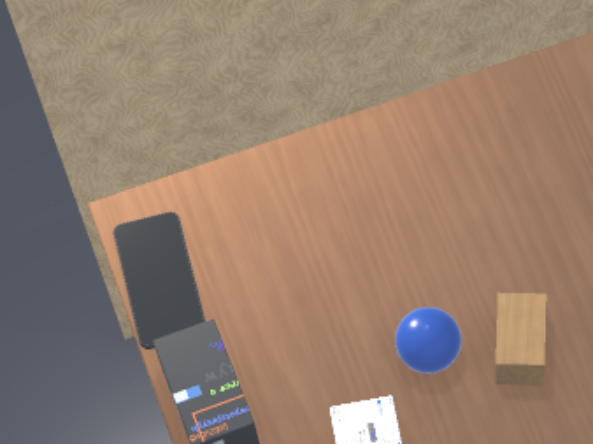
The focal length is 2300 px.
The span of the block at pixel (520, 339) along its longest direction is 0.09 metres.
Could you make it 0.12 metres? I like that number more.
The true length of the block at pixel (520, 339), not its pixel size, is 0.09 metres.
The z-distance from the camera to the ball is 2.4 metres.
